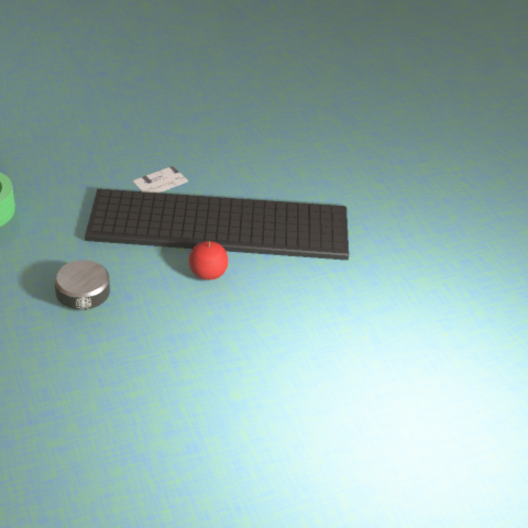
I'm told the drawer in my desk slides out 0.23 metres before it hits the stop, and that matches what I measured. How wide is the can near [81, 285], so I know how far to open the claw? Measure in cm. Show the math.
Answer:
Depth ≈ 149.6 cm
Edge pixels: (55, 284), (109, 284)
Size in pixels = 109 − 55 = 54 px
Focal length ≈ 980 px
True size = depth × size in pixels ÷ focal length = 149.6 × 54 ÷ 980 = 8.2 cm
